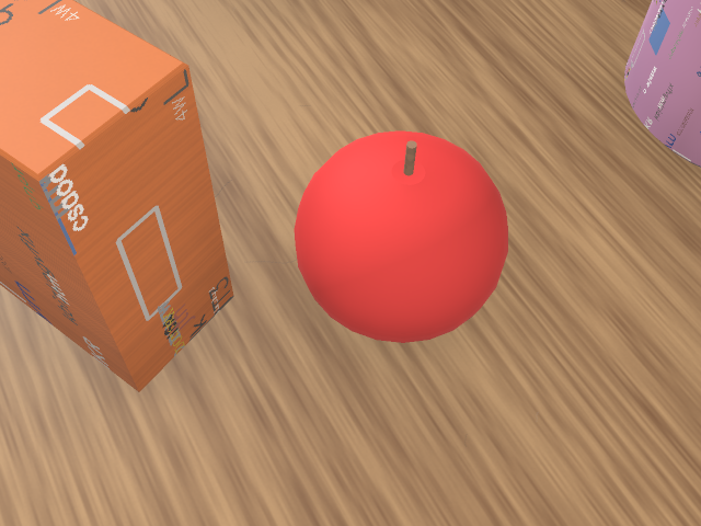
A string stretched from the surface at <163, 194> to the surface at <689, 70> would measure 17.3 cm.
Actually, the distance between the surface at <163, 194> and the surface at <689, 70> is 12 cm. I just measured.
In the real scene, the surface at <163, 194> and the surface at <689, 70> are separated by 12 cm, point to point.
